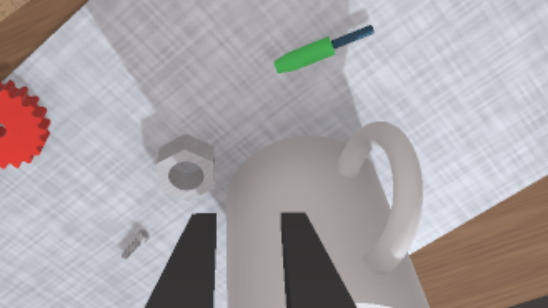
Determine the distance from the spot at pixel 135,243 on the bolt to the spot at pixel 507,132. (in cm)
19.1 cm
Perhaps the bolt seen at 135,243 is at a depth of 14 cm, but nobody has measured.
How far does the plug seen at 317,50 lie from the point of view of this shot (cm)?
23.9 cm
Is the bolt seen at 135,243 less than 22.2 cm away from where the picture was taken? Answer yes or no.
No
